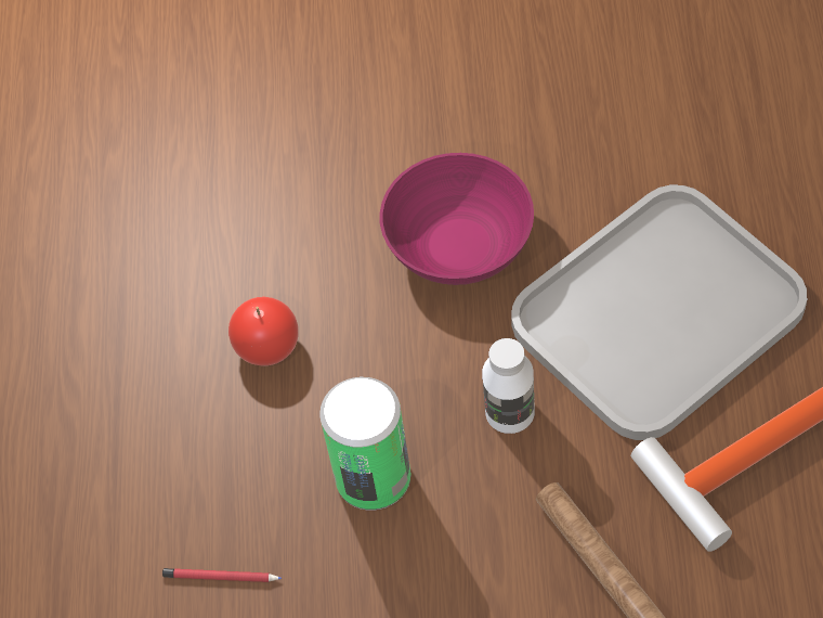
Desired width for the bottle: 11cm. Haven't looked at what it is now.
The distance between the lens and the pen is 157cm.
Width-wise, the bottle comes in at 4cm.
